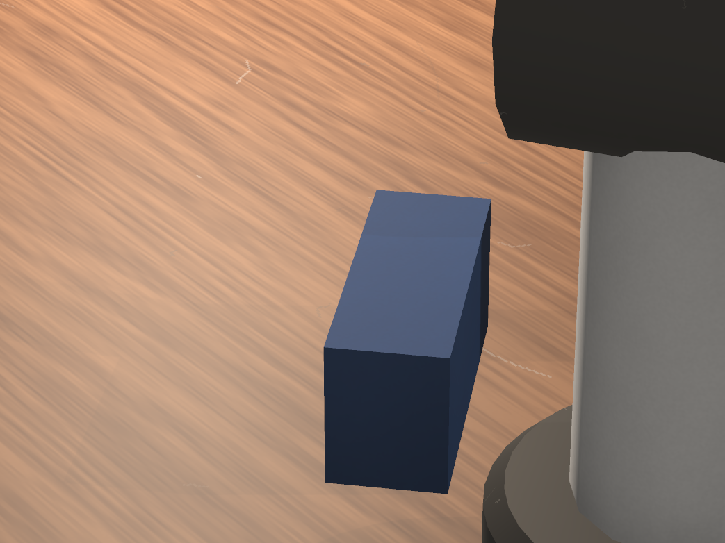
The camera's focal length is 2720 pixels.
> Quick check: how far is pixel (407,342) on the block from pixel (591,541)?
About 7.8 centimeters.
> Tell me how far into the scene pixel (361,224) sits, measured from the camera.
67.8 centimeters or so.
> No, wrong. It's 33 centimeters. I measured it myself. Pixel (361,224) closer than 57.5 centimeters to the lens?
yes
